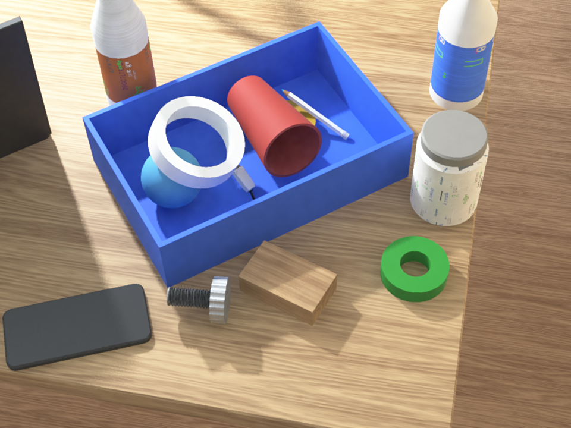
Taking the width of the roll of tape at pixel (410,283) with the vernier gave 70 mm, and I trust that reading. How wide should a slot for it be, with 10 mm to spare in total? 80 mm
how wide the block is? 59 mm
